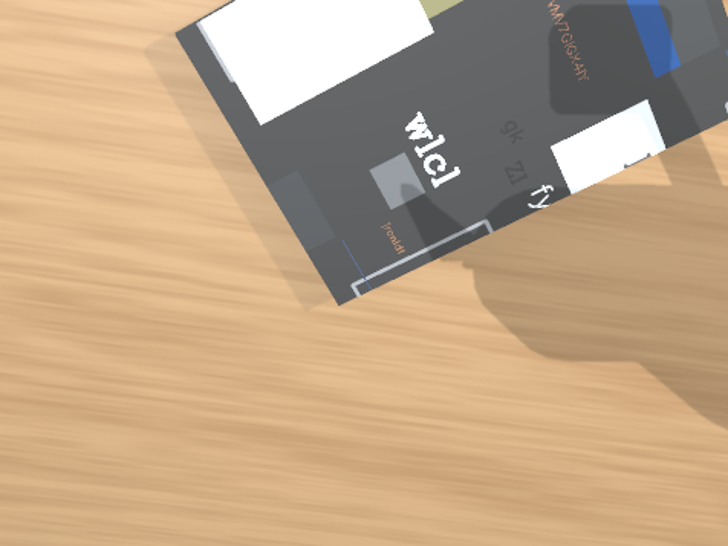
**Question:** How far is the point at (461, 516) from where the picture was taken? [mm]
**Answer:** Roughly 455 mm.

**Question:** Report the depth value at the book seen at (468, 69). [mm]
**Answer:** Roughly 333 mm.

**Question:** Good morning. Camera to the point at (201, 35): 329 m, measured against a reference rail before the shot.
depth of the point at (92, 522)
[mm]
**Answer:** Roughly 461 mm.

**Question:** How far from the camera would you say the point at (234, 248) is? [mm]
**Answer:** Roughly 388 mm.

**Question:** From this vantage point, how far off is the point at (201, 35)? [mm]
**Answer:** About 329 mm, going by the photo. Is 329 m a typo?

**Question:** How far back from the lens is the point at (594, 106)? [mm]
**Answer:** Roughly 338 mm.

